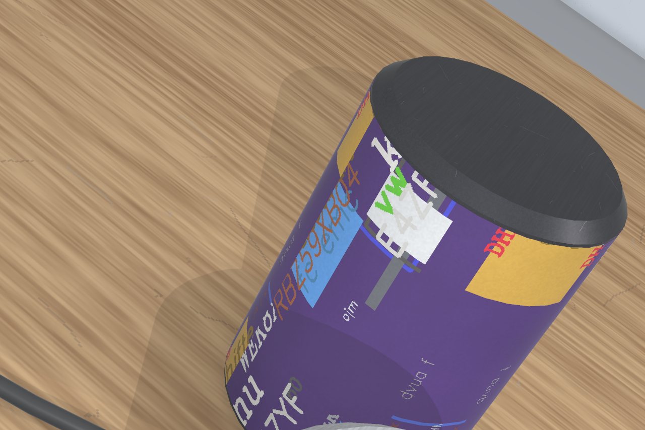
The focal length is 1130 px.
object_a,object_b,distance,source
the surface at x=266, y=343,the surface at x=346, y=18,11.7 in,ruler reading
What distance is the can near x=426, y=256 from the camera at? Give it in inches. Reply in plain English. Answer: It's 10.6 in away.
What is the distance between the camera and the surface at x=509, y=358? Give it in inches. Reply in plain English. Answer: That's 11.6 in.
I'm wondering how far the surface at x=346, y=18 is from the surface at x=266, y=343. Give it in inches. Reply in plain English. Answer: It comes to 11.7 in.
